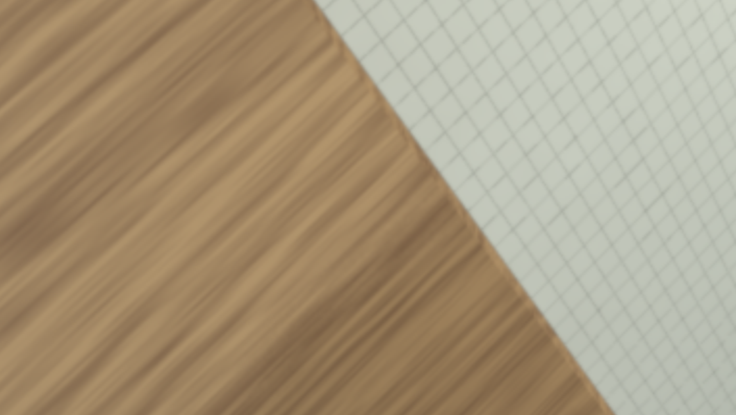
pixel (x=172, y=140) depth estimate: 11 cm
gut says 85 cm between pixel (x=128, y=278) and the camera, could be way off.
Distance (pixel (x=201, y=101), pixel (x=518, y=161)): 104 cm
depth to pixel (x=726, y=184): 131 cm
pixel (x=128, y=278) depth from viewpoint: 11 cm
